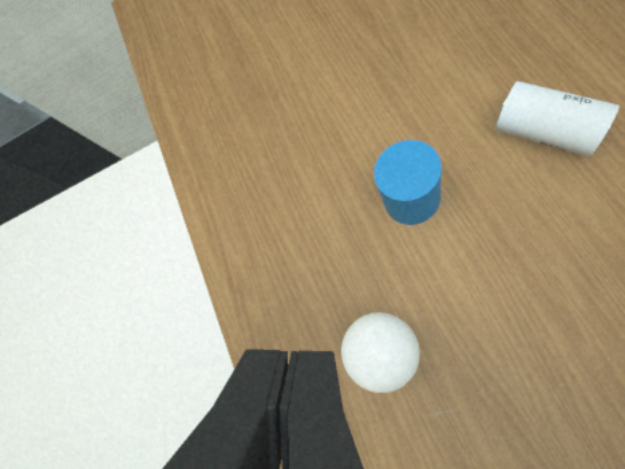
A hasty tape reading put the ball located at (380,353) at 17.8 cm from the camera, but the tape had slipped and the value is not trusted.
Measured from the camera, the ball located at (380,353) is 15.6 cm away.
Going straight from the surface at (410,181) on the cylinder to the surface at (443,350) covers 9.2 cm.
